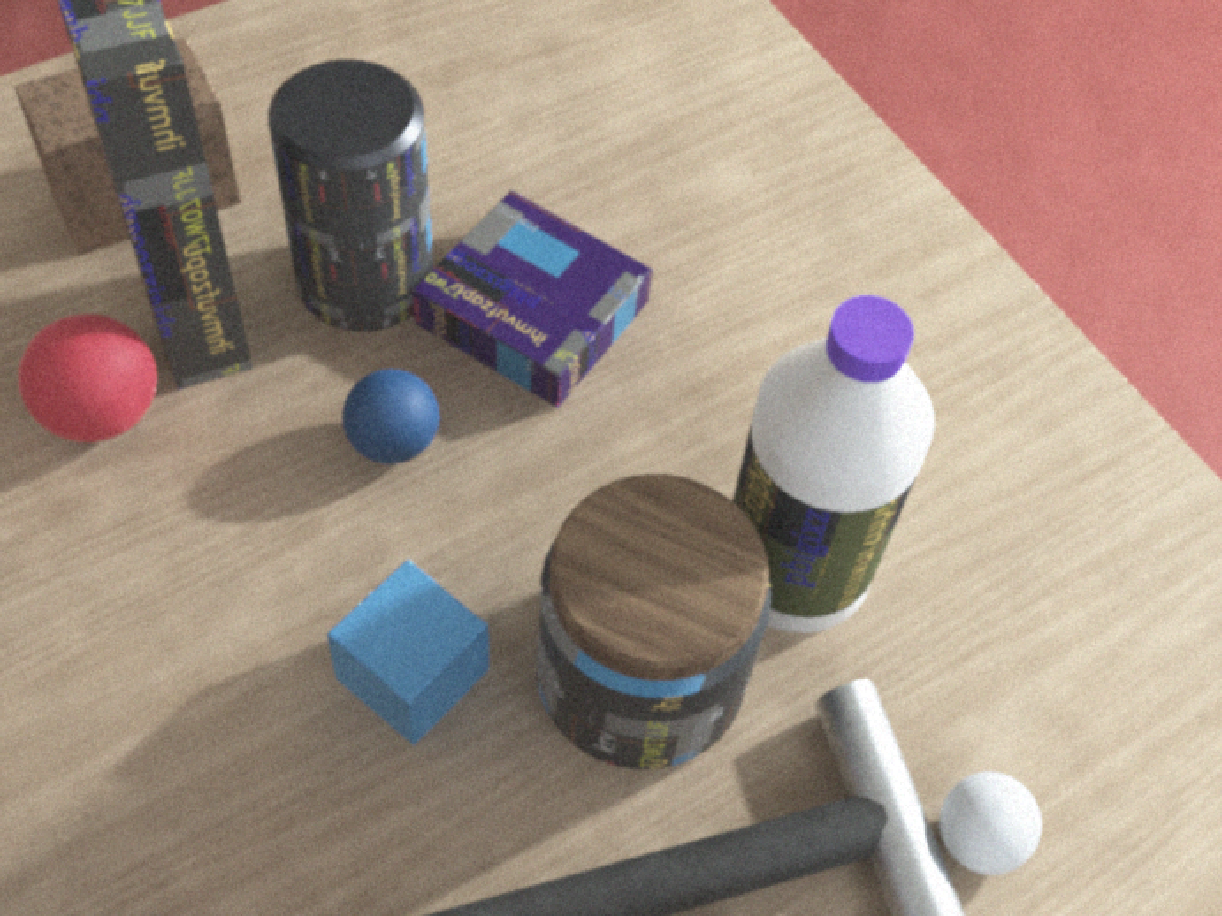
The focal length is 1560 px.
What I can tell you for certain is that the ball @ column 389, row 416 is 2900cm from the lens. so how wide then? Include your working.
2900cm can't be right, so I'll go by the picture.
Distance from the camera ≈ 69.1 cm
Opposite edges: (356, 450), (424, 382)
Apparent size = √((424 - 356)² + (450 - 382)²) = 96 px
Physical size = distance from the camera · apparent size / focal length = 69.1 · 96 / 1560 = 4.3 cm
